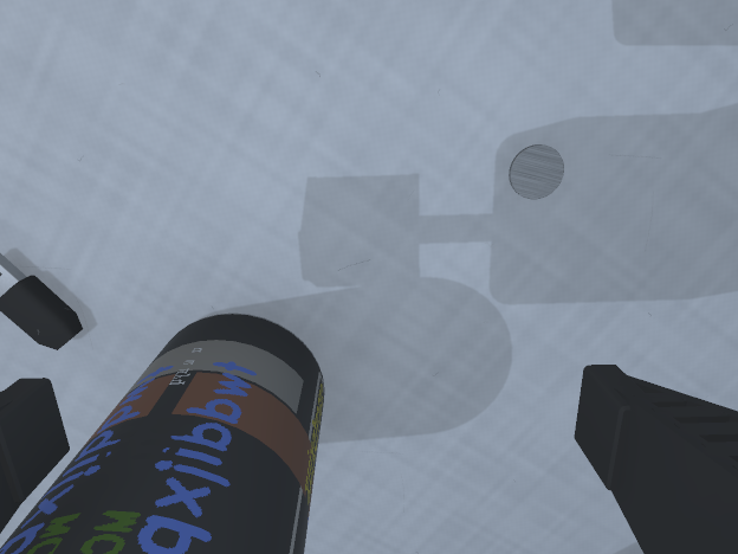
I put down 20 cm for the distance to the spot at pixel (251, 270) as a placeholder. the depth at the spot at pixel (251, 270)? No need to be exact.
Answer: roughly 17 cm
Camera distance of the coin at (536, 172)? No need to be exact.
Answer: roughly 16 cm
